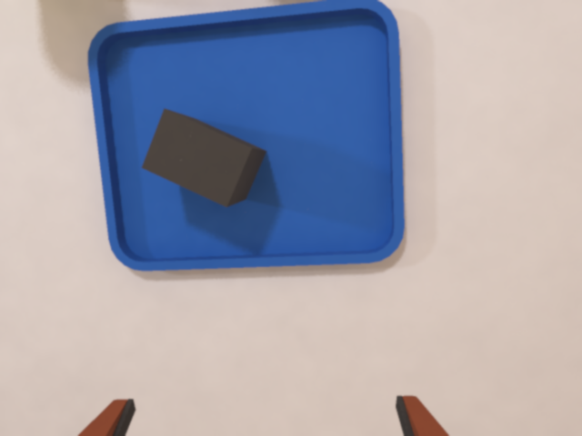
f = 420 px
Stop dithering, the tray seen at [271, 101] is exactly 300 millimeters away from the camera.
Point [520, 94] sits 285 millimeters from the camera.
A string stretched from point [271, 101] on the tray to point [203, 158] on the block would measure 78 millimeters.
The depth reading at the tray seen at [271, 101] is 300 millimeters.
